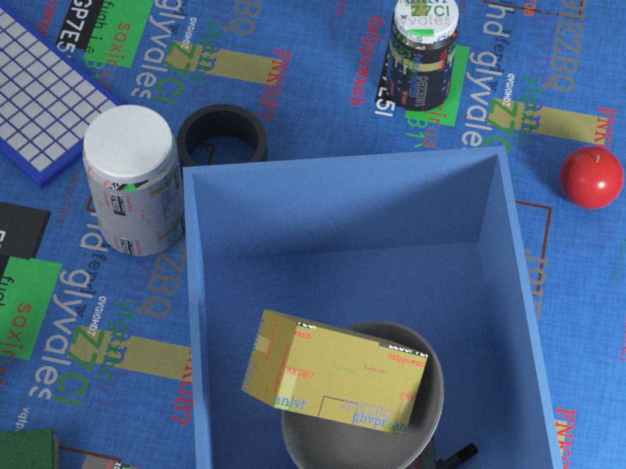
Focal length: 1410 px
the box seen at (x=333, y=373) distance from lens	116.9 cm
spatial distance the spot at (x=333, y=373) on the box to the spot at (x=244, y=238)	27.8 cm
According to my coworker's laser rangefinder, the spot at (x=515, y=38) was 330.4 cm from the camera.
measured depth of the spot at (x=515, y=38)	330.4 cm
